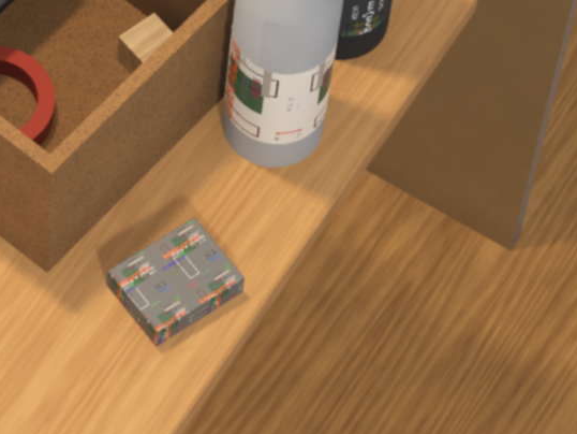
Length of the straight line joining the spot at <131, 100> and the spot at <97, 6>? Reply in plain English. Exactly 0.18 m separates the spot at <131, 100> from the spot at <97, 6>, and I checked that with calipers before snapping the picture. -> 0.18 m, going by the figure you gave.
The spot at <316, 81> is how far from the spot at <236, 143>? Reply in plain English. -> 0.1 m
